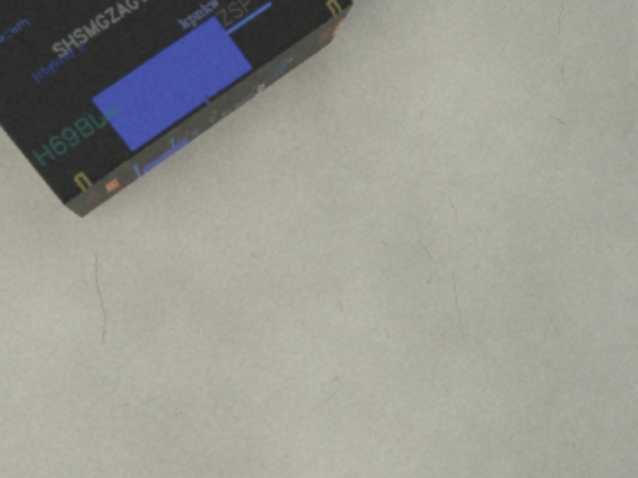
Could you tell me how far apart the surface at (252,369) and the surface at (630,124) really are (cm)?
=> ~10.5 cm
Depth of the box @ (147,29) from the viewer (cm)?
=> Approximately 15.9 cm.
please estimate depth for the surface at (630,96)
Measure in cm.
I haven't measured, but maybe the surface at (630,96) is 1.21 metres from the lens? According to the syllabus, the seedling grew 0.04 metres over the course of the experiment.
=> 20.3 cm or so.
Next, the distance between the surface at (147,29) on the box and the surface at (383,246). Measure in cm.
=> Roughly 6.7 cm in a straight line.
